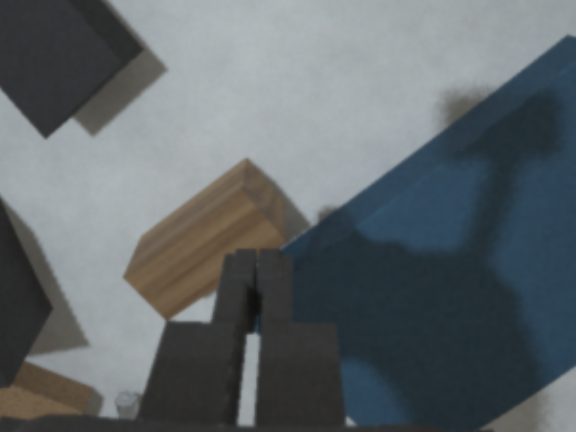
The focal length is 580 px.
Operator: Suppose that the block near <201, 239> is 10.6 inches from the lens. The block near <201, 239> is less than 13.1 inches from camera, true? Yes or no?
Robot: Yes.
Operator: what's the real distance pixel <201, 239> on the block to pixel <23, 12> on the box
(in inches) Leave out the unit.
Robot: 5.2
